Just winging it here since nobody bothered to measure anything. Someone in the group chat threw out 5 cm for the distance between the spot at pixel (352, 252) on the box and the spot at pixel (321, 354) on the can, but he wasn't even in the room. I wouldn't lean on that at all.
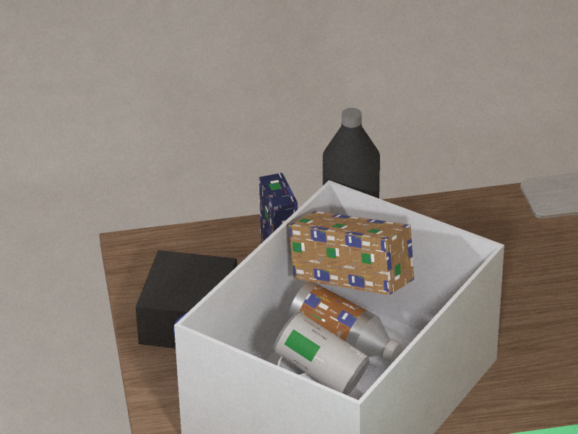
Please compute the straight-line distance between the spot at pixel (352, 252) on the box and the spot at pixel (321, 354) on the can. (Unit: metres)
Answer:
Approximately 0.18 metres.
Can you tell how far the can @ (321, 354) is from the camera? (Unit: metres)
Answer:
It's about 2.64 metres away.
